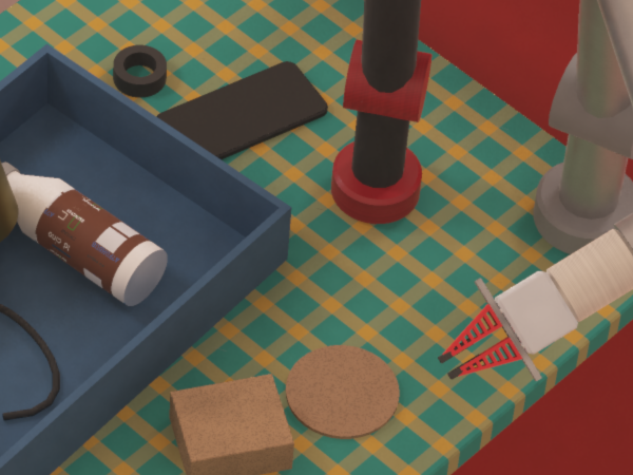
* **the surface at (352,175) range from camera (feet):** 10.1
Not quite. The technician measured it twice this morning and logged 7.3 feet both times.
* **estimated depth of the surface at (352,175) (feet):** 7.3
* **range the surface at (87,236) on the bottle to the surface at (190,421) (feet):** 0.5
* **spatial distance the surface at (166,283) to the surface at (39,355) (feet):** 0.3
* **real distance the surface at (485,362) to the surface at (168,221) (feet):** 1.1
